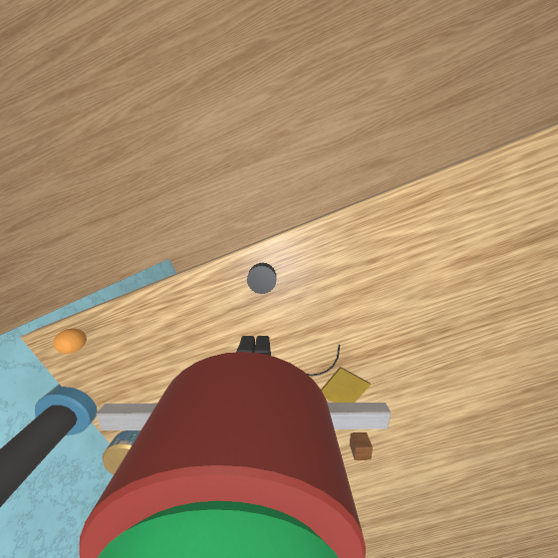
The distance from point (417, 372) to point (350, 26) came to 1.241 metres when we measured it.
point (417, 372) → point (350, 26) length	1.241 metres
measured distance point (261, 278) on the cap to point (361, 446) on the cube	0.36 metres
